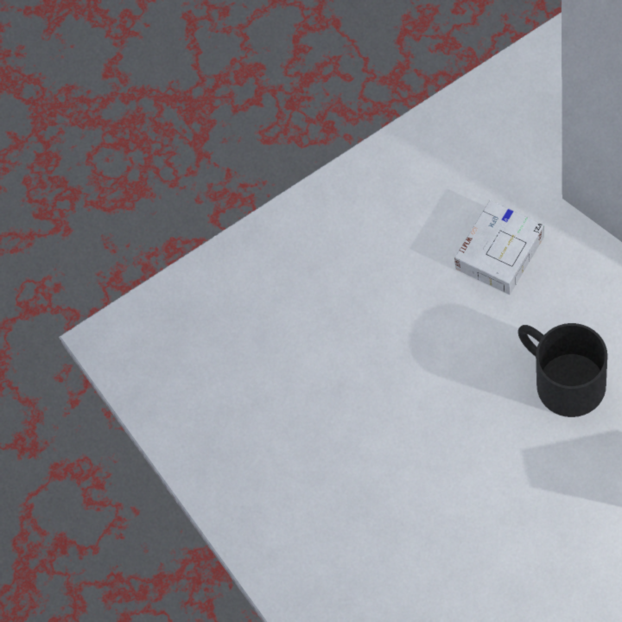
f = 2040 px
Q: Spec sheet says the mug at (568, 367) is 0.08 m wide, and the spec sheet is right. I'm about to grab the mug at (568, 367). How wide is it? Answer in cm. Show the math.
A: Physical size ≈ 8.0 cm (given)
No estimate is needed, so the answer is 8.0 cm.
